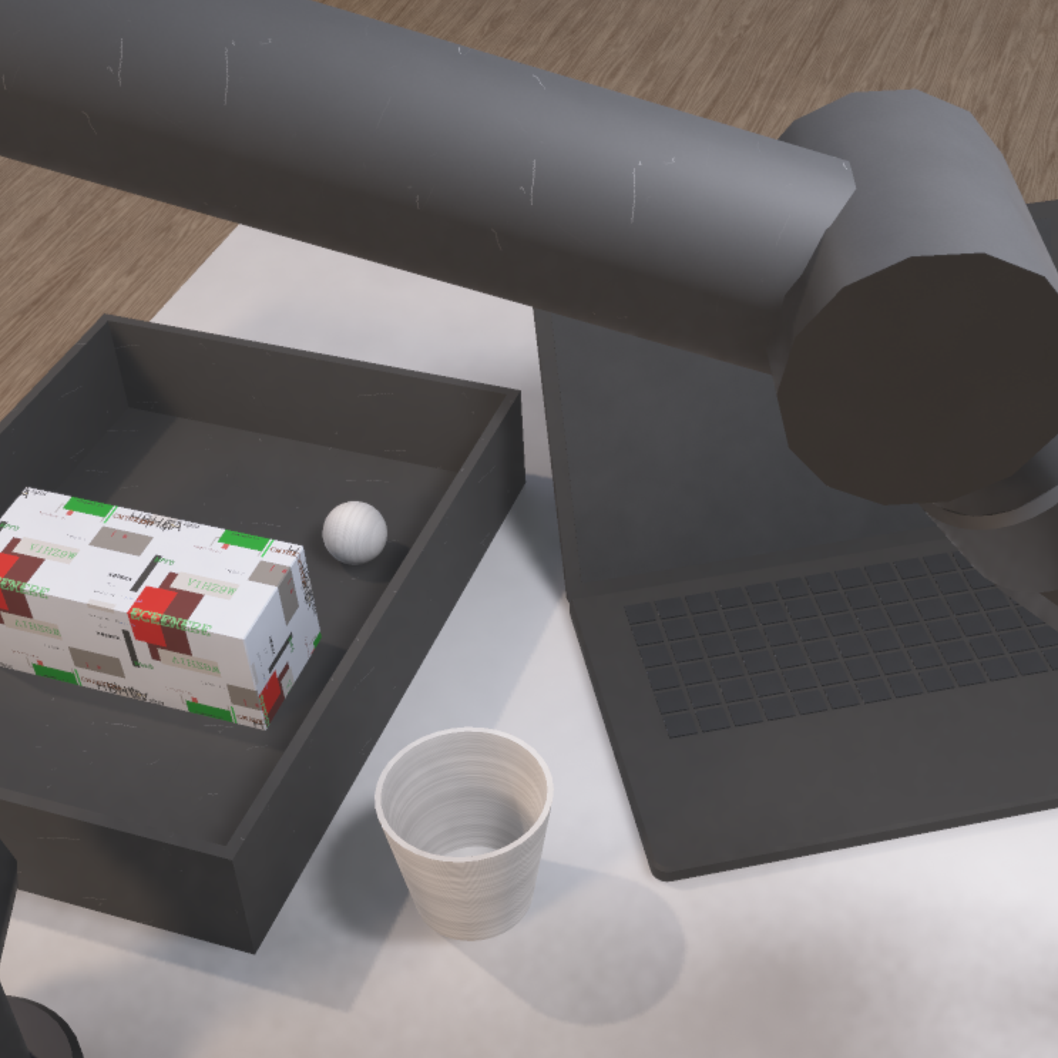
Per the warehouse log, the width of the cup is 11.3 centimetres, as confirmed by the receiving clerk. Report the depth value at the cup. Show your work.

Actual size ≈ 11.3 cm (given)
Edges: (378, 815), (541, 847)
Size in the image = √((541 − 378)² + (847 − 815)²) = 166 px
Focal length ≈ 1780 px
Distance from the camera = focal length × actual size ÷ size in the image = 1780 × 11.3 ÷ 166 = 121.2 cm
